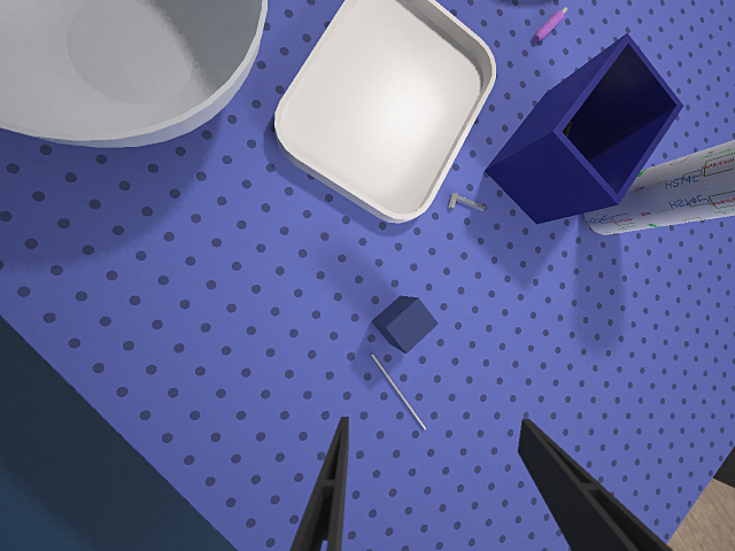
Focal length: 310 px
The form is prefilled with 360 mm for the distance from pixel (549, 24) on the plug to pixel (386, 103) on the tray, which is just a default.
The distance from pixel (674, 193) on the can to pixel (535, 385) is 195 mm.
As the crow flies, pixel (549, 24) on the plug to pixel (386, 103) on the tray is 191 mm.
